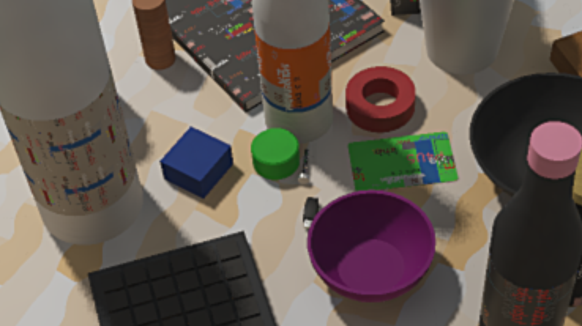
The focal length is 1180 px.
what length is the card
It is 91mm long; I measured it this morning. The true length of the card, not its pixel size, is 91mm.
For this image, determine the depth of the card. The card is at a depth of 1067mm.
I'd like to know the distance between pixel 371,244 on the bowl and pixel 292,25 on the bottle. A string stretched from pixel 371,244 on the bowl to pixel 292,25 on the bottle would measure 197mm.
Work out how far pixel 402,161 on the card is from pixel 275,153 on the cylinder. In the real scene, pixel 402,161 on the card and pixel 275,153 on the cylinder are separated by 117mm, point to point.
